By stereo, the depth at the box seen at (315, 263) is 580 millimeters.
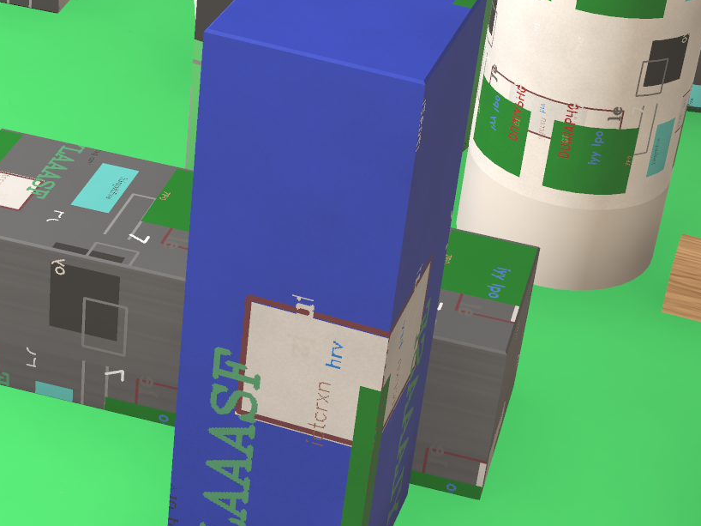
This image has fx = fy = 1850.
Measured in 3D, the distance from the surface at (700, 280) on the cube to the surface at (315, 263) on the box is 304 millimeters.
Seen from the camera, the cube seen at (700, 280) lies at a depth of 833 millimeters.
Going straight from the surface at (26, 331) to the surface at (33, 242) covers 41 millimeters.
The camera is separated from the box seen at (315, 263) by 580 millimeters.
